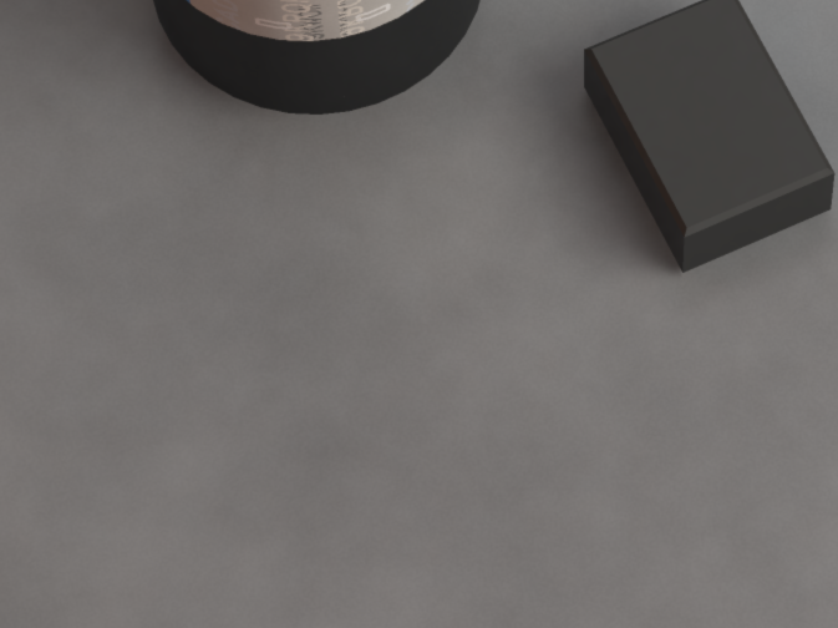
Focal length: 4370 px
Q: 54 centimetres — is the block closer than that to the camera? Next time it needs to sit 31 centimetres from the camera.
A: nope
